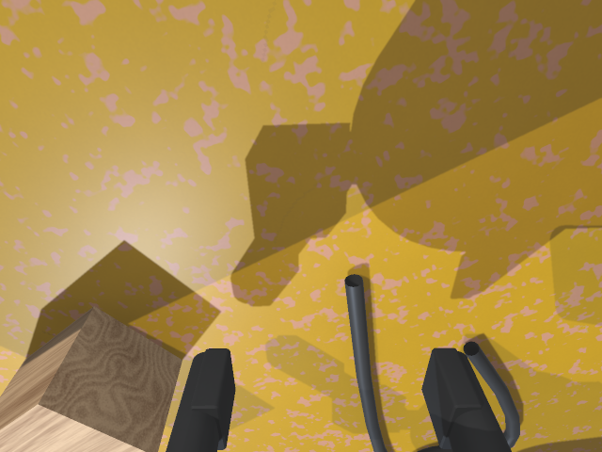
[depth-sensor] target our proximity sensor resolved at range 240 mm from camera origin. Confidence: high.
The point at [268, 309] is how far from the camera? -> 138 mm.
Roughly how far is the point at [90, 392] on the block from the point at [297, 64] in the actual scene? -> 115 mm.
